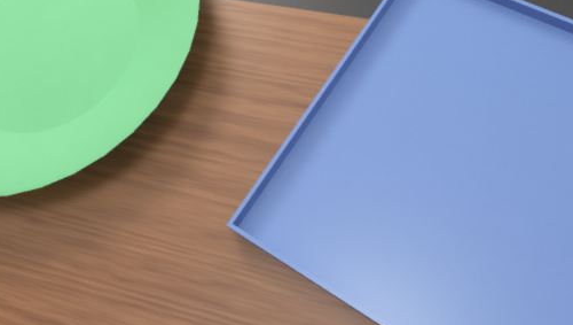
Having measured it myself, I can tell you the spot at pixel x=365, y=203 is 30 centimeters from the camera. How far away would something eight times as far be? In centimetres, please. 240 centimeters
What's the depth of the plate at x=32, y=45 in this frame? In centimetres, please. 38.7 centimeters
